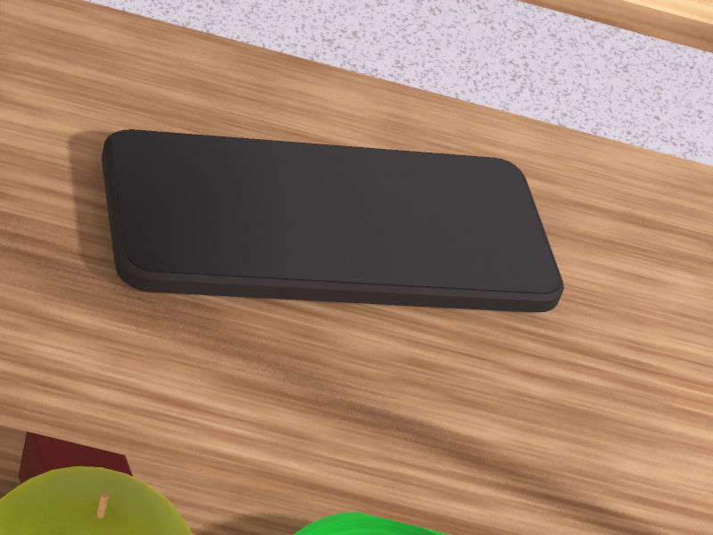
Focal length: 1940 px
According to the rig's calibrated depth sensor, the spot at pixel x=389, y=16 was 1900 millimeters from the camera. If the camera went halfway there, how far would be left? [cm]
95
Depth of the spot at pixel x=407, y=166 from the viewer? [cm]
55.6
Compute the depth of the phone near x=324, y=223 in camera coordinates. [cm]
52.8
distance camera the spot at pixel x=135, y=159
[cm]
52.9
